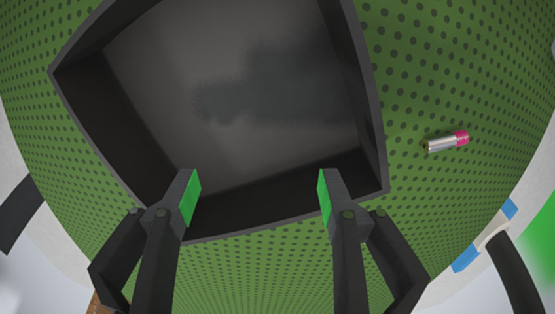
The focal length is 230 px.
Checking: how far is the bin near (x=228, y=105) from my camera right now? ~15.6 cm.
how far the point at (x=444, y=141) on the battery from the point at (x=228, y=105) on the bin ~18.5 cm.
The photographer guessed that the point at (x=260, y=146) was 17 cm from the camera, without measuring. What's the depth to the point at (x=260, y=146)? ~17.6 cm.
